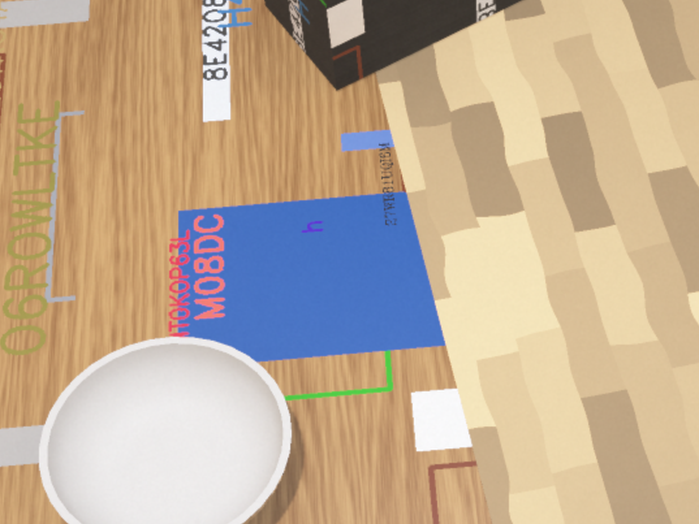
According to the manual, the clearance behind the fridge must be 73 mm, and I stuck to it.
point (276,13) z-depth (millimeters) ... 747
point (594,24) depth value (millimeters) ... 736
